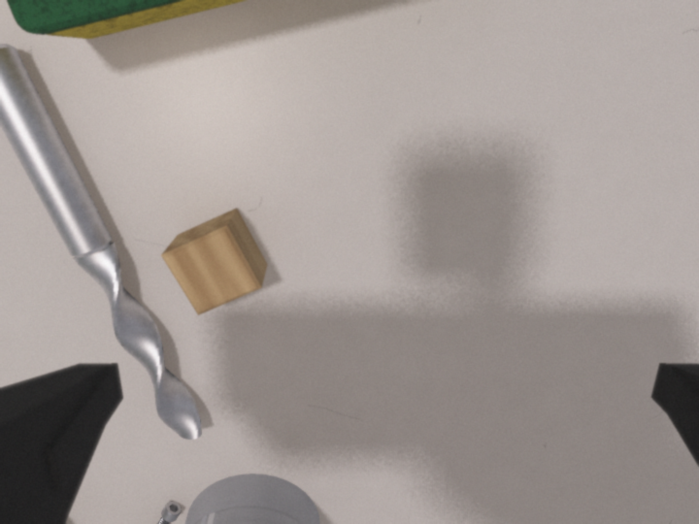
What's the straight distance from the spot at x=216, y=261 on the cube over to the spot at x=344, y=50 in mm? Approximately 66 mm.
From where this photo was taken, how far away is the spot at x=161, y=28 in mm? About 136 mm.
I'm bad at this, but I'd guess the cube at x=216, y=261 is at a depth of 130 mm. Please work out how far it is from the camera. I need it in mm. Depth: 139 mm.
